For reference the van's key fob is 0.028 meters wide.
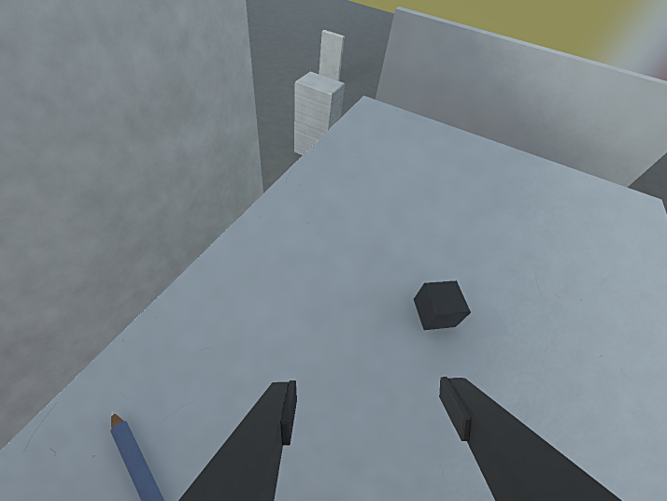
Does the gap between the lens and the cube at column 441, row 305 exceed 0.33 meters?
No
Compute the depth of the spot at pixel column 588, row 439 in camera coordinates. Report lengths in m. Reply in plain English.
Roughly 0.251 meters.
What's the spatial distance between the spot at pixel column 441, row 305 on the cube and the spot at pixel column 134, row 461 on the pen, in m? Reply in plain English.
Somewhere around 0.258 meters.
